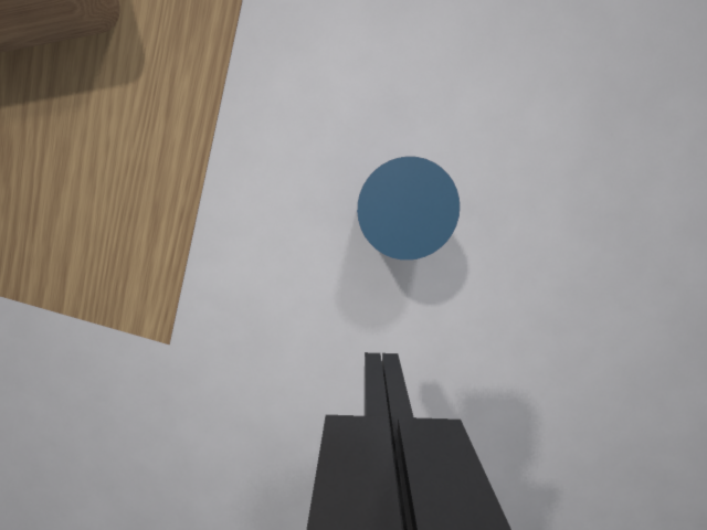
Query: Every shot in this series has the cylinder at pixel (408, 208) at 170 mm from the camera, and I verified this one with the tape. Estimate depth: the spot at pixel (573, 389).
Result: about 273 mm
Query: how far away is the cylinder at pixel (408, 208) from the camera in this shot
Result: 170 mm
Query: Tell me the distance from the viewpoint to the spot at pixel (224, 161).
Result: about 245 mm
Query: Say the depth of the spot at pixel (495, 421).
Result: about 280 mm
